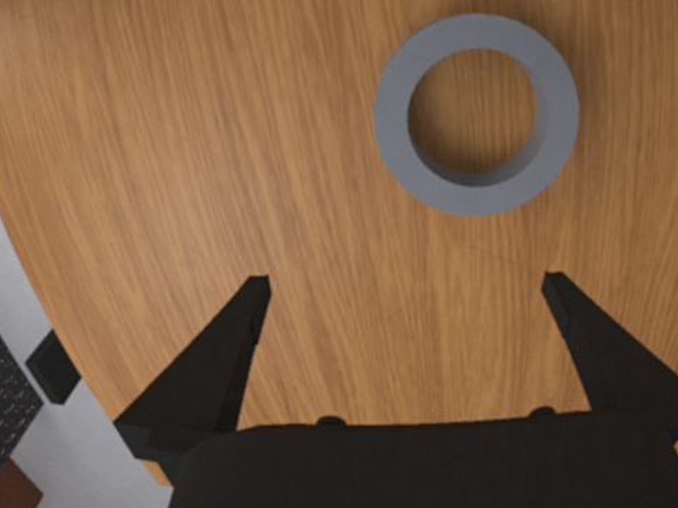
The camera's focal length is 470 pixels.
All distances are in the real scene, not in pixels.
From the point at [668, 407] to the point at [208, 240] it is 28.5 cm.
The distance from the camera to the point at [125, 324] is 36.5 cm.
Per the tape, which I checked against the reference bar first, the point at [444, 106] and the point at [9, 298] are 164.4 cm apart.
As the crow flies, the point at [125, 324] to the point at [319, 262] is 17.2 cm.
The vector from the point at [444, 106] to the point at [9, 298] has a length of 164.4 cm.
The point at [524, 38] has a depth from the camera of 18.6 cm.
